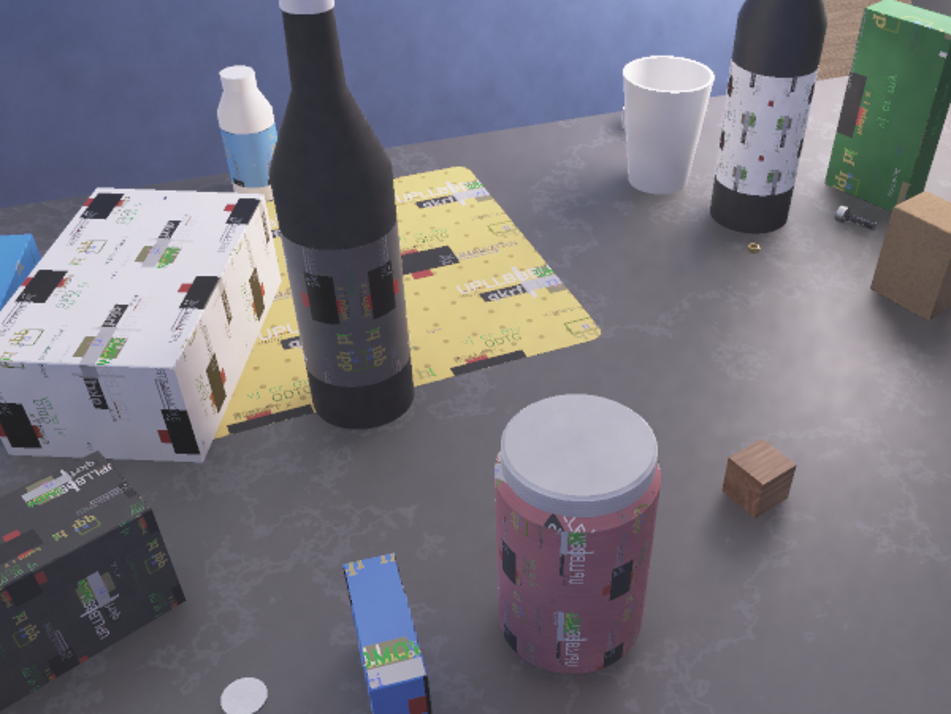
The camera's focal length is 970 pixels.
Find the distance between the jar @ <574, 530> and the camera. 473 millimetres
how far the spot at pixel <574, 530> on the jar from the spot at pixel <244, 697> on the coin 218 millimetres
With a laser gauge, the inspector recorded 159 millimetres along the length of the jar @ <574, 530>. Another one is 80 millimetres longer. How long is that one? 239 millimetres
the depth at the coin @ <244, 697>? 541 millimetres
